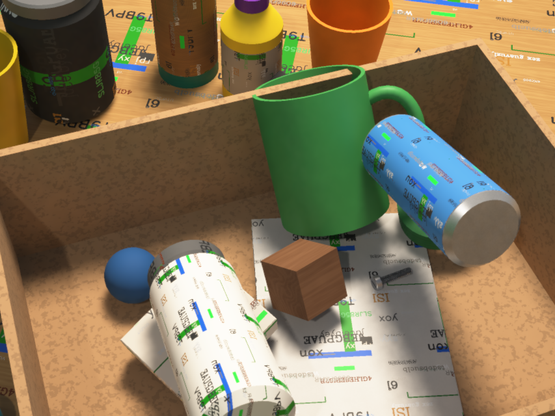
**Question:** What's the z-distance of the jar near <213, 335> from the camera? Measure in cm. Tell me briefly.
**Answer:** Estimated at 50.8 centimeters.

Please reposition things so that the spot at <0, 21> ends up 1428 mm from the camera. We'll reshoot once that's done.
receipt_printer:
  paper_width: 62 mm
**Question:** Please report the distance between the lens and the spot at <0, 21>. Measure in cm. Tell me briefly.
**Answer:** 87.7 centimeters from the camera.

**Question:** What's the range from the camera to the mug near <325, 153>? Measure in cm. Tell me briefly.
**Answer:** Close to 62.3 centimeters.

